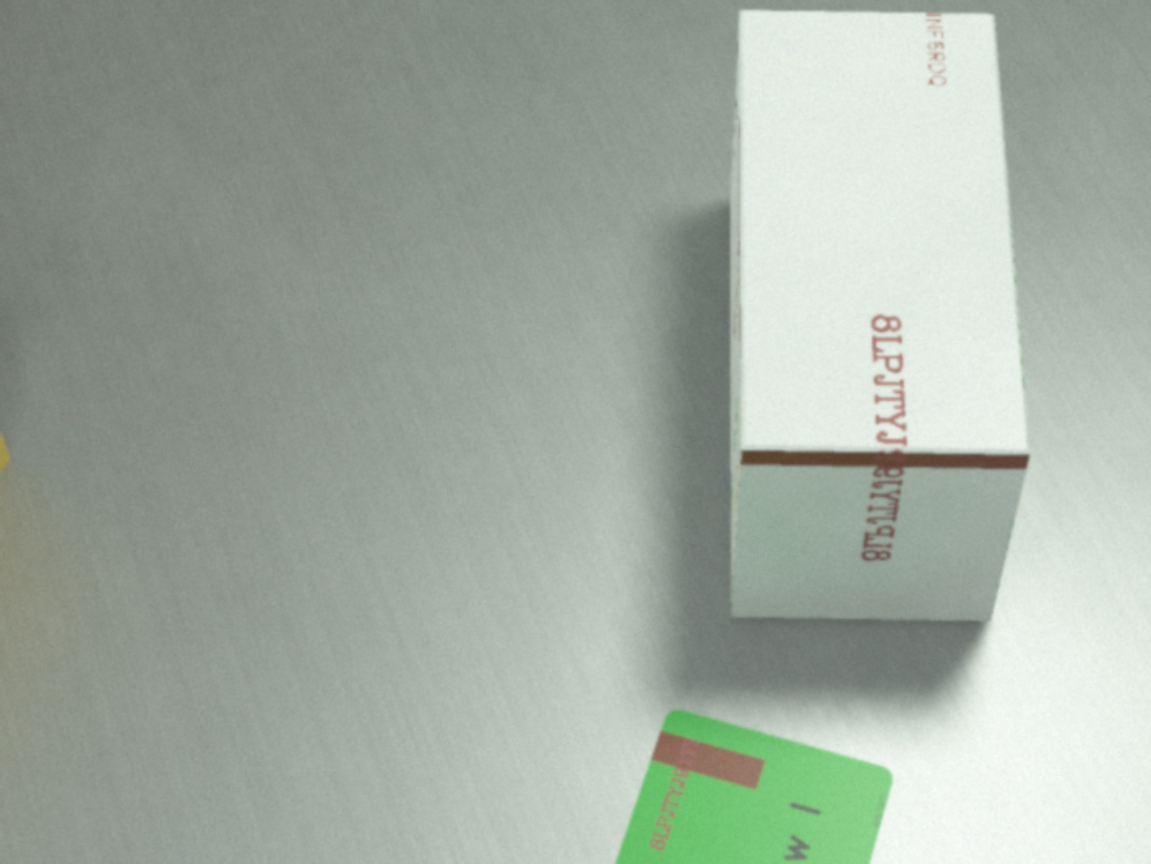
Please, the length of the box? Roughly 144 millimeters.
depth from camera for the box Roughly 551 millimeters.
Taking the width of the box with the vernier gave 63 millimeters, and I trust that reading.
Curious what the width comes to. 63 millimeters.
